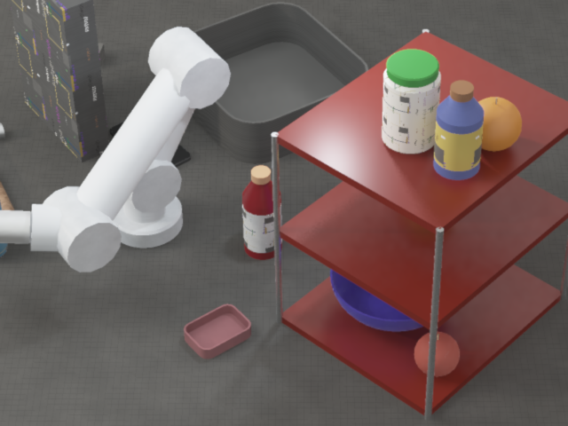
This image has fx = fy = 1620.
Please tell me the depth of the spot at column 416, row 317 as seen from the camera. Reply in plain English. It's about 7.2 feet away.
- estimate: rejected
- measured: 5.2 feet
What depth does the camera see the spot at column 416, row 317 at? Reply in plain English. 5.2 feet from the camera.
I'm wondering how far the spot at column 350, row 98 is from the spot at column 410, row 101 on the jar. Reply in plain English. It comes to 0.4 feet.
